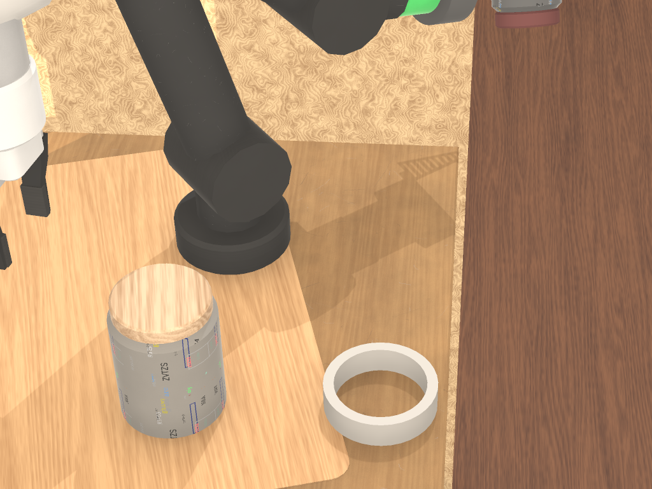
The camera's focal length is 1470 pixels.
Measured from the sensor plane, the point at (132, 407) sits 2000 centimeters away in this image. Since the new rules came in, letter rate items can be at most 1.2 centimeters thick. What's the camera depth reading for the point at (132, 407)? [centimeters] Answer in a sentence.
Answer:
Roughly 116.6 centimeters. The 2000 centimeters figure must have the wrong number or unit.
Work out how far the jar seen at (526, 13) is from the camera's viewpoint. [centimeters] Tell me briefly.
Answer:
137.3 centimeters from the camera.
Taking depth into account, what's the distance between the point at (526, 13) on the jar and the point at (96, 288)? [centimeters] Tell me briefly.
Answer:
Roughly 47.2 centimeters in a straight line.
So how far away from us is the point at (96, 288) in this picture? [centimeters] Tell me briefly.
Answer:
Estimated at 132.3 centimeters.
